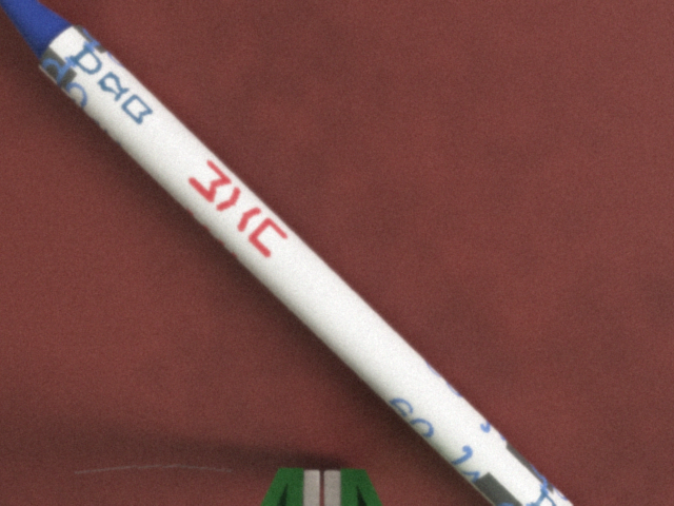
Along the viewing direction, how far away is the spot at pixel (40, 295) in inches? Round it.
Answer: 5 inches.
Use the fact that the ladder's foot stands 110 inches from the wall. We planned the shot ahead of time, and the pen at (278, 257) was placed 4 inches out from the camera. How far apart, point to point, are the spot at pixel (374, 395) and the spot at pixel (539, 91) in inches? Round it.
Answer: 2 inches.
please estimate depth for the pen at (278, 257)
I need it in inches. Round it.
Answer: 4 inches.
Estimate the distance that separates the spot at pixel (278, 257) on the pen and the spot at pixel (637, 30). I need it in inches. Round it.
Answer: 2 inches.
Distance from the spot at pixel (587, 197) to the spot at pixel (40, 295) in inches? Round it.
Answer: 3 inches.
